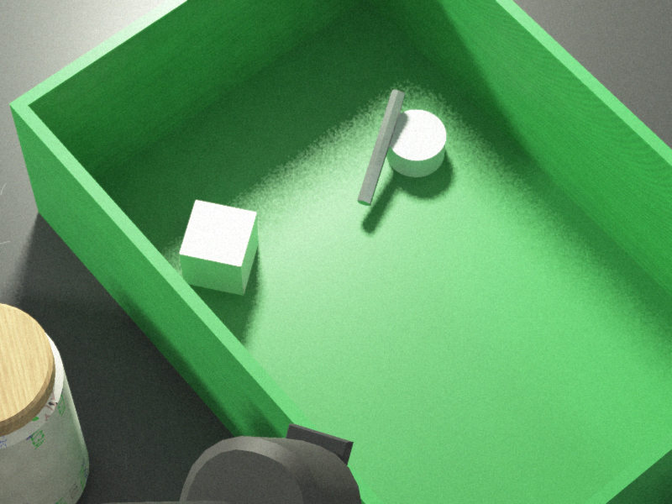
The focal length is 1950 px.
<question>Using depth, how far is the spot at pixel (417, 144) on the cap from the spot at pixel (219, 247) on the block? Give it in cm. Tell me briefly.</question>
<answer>Around 14.2 cm.</answer>
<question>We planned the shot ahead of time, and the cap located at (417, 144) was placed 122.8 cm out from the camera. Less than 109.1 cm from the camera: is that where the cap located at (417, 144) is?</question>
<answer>nope</answer>
